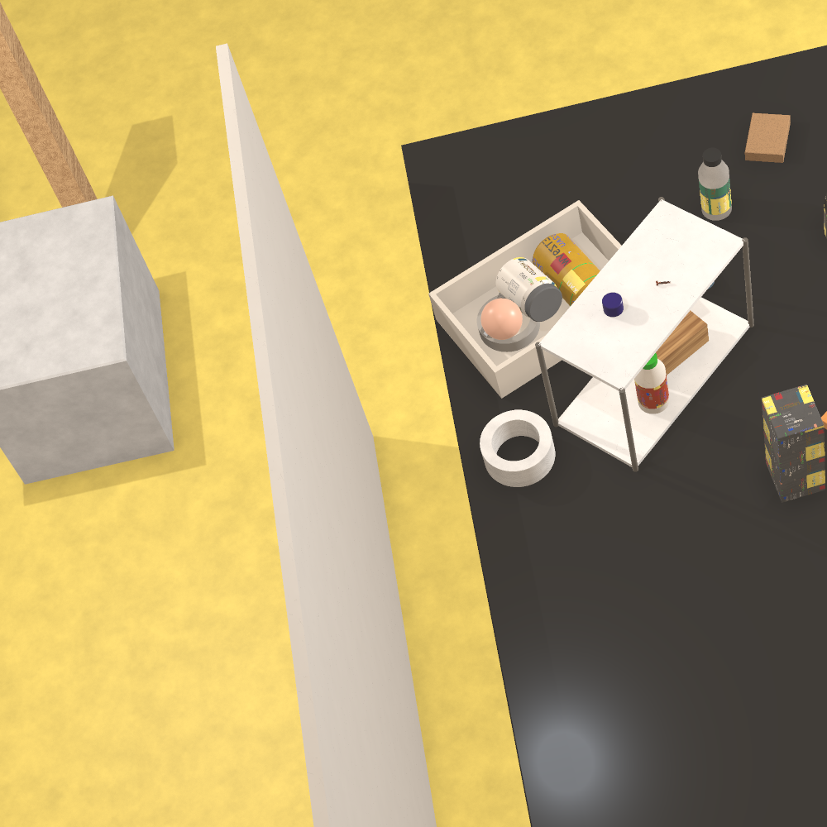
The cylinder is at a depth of 3.01 m.
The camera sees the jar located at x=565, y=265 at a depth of 3.29 m.
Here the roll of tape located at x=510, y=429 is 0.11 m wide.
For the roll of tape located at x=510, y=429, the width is 0.11 m.
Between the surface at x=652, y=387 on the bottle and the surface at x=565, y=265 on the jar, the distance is 0.29 m.
